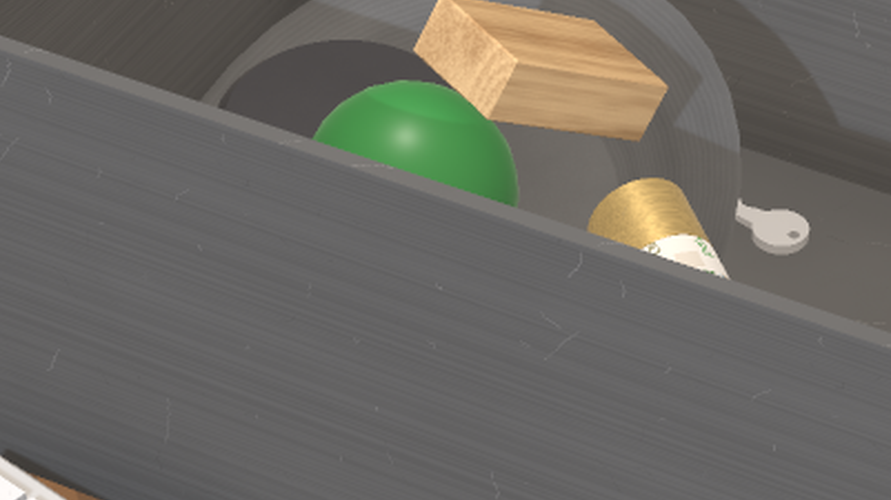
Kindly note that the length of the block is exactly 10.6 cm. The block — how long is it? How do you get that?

Physical size ≈ 10.6 cm, as given
There's nothing to calculate: the length is 10.6 cm.
